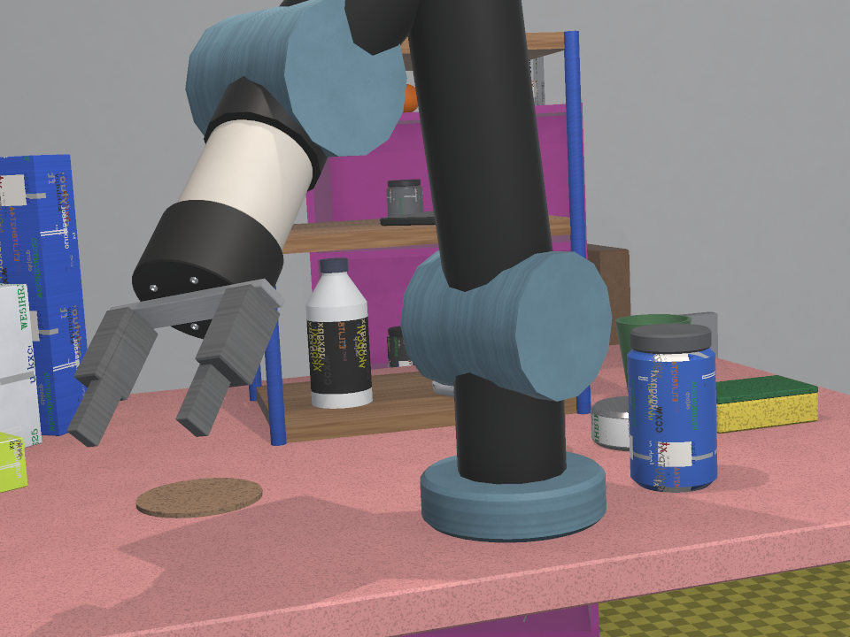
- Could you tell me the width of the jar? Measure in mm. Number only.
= 66
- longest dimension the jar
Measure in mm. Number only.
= 131
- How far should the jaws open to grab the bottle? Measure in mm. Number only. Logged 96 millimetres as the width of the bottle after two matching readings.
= 96
